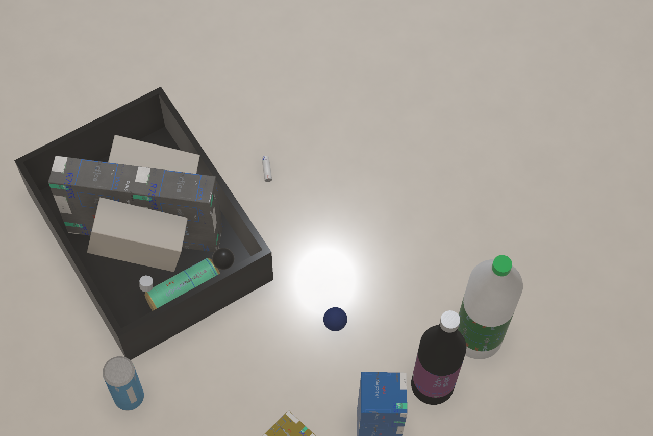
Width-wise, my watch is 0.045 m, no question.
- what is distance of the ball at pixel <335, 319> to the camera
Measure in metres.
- ~2.15 m.
